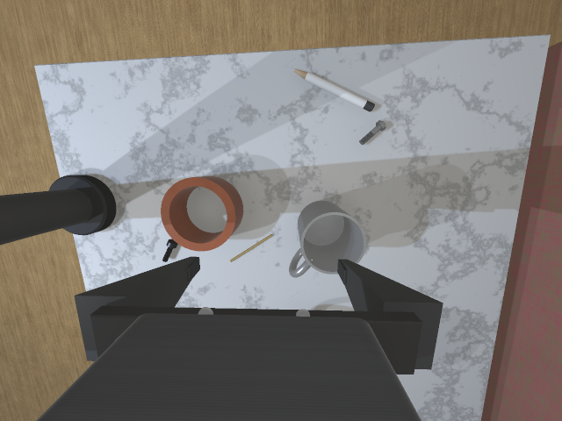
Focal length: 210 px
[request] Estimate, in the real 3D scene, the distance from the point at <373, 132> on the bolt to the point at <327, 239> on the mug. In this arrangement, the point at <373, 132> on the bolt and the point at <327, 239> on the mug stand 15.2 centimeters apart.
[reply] 15.2 centimeters, going by the figure you gave.
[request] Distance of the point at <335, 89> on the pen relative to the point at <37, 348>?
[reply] It comes to 202.3 centimeters.
